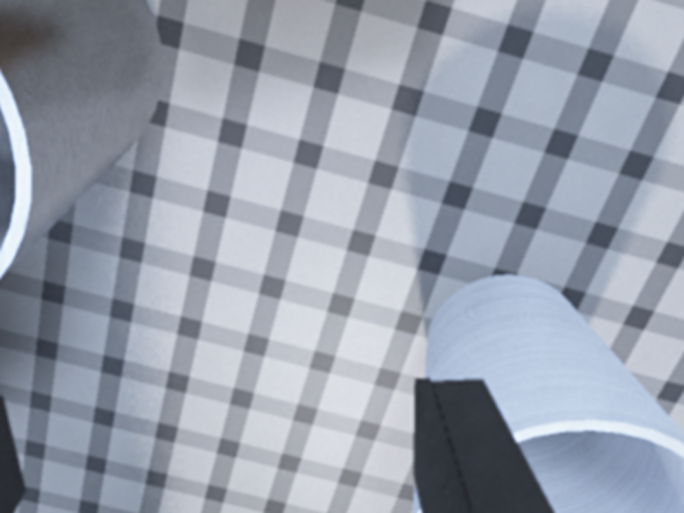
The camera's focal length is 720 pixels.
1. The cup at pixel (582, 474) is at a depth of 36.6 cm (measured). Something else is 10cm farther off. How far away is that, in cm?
46.6
